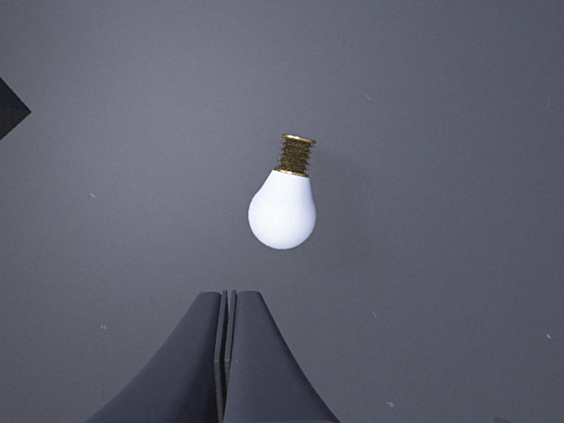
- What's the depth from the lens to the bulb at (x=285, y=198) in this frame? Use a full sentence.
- In camera coordinates, the bulb at (x=285, y=198) has a depth of 210 millimetres.
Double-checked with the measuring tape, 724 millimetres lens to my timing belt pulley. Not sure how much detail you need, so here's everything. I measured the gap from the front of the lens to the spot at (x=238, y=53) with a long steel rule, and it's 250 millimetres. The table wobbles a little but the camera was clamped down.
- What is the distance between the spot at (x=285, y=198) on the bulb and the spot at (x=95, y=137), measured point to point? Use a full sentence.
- In the real scene, the spot at (x=285, y=198) on the bulb and the spot at (x=95, y=137) are separated by 89 millimetres, point to point.
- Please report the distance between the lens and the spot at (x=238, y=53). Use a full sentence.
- The distance from the camera to the spot at (x=238, y=53) is 250 millimetres.
